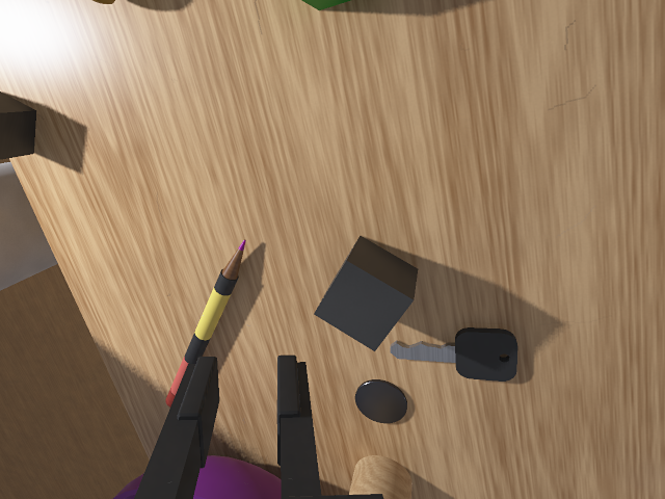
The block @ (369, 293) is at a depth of 0.149 metres.
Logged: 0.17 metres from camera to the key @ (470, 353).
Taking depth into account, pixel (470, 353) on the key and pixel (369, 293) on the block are 0.056 metres apart.
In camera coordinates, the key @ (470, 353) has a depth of 0.17 metres.
